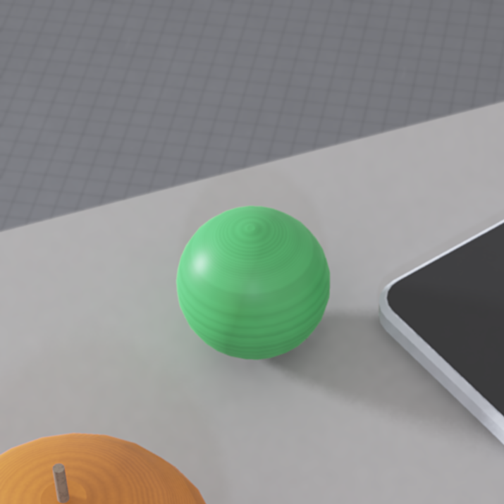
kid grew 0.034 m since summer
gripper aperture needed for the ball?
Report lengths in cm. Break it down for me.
Depth ≈ 52.5 cm
Edges: (199, 336), (307, 228)
Size in the image = √((307 − 199)² + (336 − 228)²) = 153 px
Focal length ≈ 2050 px
True size = depth × size in the image ÷ focal length = 52.5 × 153 ÷ 2050 = 3.9 cm
